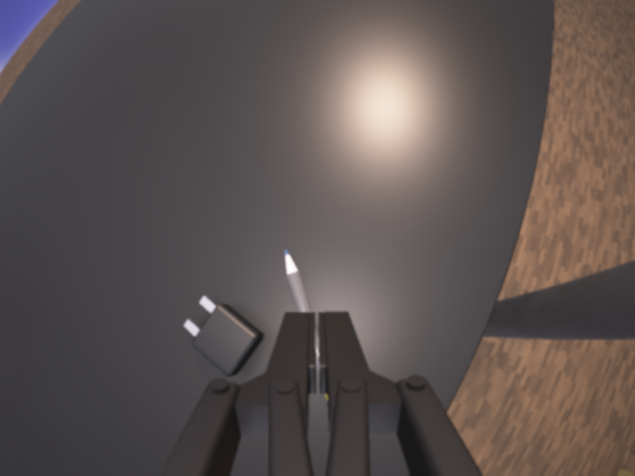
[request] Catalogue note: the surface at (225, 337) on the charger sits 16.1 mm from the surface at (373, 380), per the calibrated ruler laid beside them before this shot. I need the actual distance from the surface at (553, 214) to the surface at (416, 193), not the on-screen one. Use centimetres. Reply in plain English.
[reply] It comes to 112.9 centimeters.
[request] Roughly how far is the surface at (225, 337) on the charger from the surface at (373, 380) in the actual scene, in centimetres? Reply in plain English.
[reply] About 16.1 centimeters, going by the photo. Is 16.1 mm a typo?
